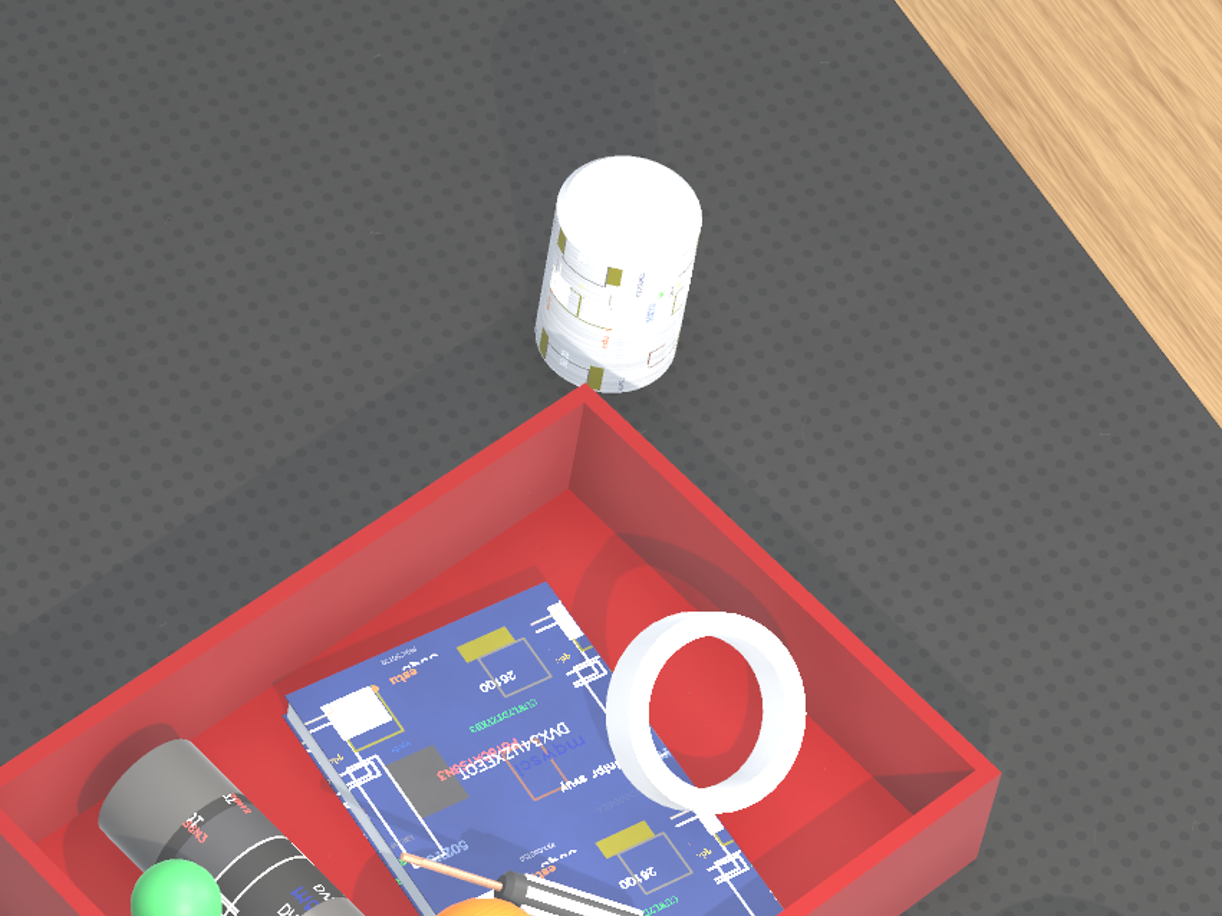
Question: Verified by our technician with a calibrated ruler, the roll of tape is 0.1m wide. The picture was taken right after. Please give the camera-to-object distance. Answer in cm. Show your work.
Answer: Actual span = 10.0 cm (your figure)
Edge pixels: (606, 712), (804, 712)
Span in the image = 804 − 606 = 198 px
Focal length ≈ 6340 px
Distance = focal length × actual span ÷ span in the image = 6340 × 10.0 ÷ 198 = 320.2 cm
